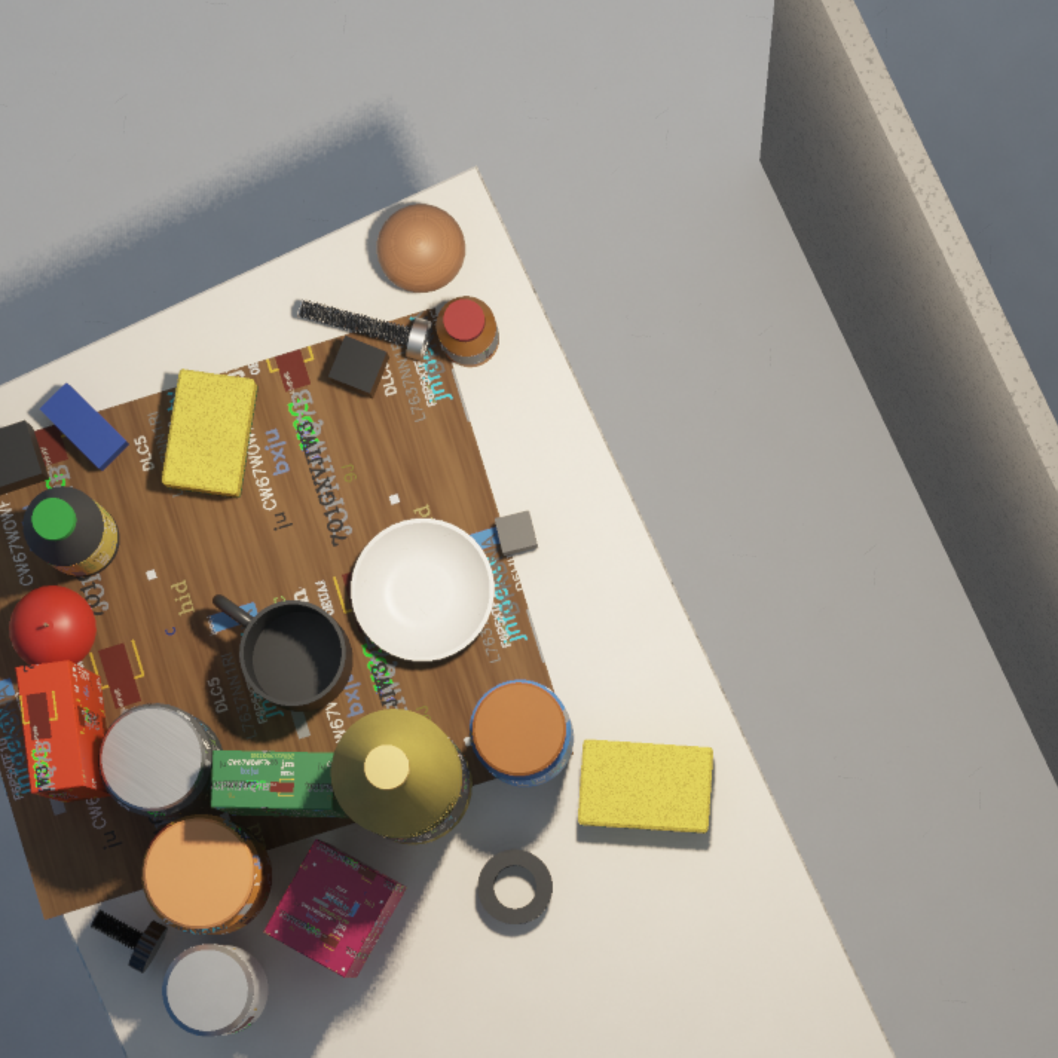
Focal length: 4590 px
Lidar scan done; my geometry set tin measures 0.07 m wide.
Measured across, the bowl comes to 0.11 m.
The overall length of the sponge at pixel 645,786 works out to 0.1 m.
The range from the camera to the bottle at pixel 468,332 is 3.35 m.
